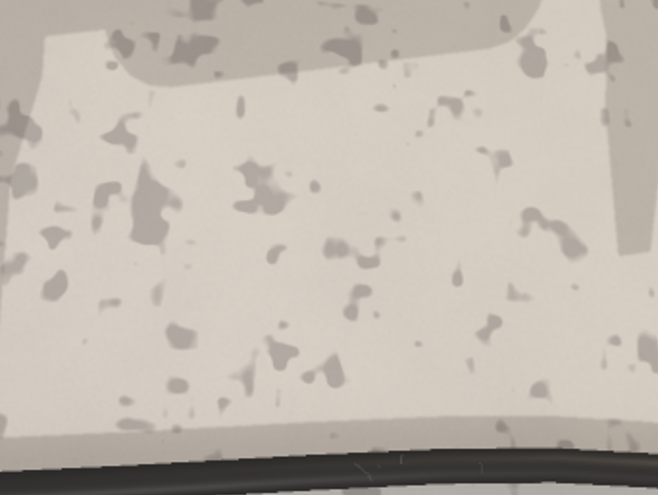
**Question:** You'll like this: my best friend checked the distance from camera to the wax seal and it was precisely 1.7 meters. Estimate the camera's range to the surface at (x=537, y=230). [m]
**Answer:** 0.178

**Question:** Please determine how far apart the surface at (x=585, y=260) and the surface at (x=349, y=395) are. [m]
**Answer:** 0.052

